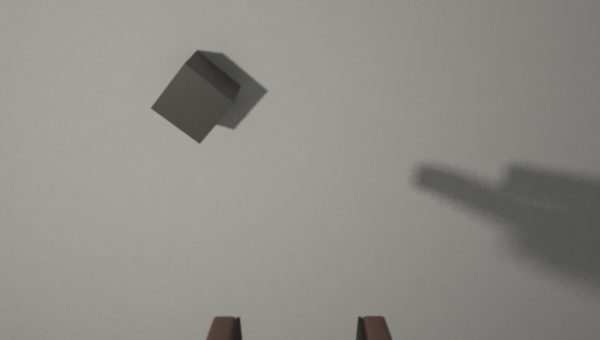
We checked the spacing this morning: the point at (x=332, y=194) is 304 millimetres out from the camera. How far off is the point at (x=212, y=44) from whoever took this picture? 250 millimetres
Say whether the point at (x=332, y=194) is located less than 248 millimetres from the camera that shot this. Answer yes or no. No
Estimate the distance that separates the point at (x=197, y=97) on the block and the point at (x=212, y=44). 41 millimetres
